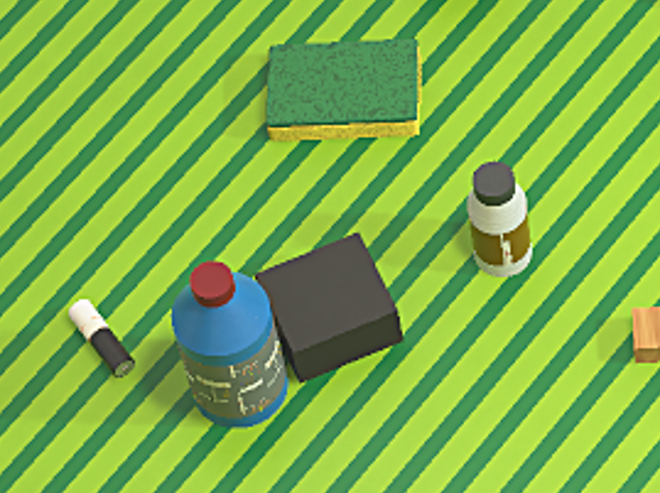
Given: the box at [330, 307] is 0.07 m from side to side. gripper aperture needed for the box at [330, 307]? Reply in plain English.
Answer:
The true width of the box at [330, 307] is 0.07 m.
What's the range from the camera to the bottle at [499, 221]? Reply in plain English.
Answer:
The depth of the bottle at [499, 221] is 1.99 m.
